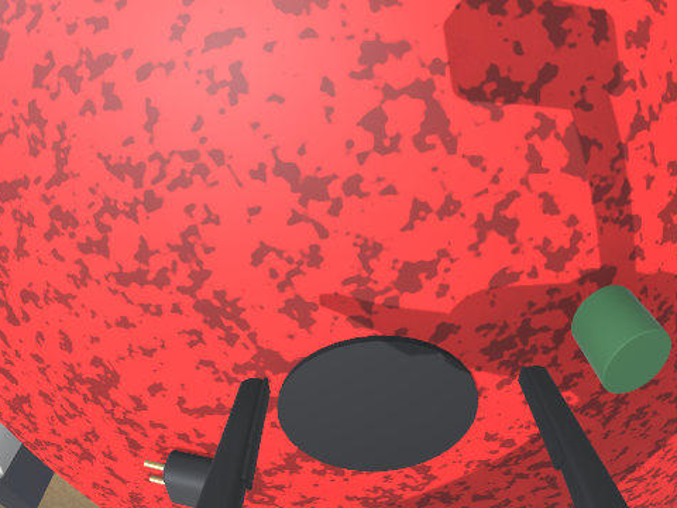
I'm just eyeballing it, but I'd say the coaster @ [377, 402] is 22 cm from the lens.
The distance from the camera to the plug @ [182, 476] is 21.1 cm.
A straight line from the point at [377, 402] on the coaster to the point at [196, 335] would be 9.2 cm long.
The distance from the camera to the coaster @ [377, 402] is 19.6 cm.
